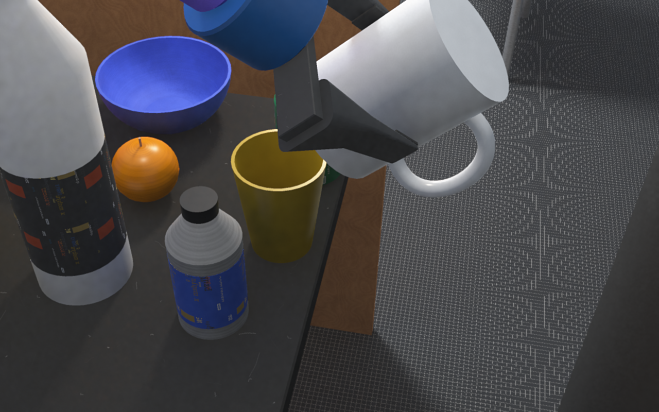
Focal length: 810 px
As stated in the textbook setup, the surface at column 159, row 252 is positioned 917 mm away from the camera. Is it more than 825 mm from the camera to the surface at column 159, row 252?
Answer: yes
